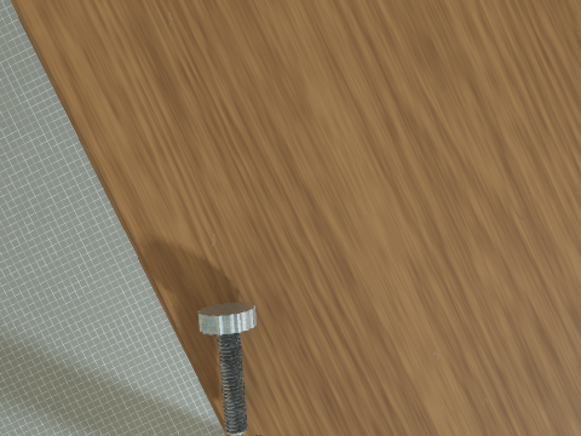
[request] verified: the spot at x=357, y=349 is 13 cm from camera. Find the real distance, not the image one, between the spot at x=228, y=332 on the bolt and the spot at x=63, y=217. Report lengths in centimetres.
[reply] 82 cm
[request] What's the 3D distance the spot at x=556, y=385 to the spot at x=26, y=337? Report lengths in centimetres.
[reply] 90 cm
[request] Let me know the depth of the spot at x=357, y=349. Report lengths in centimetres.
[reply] 13 cm
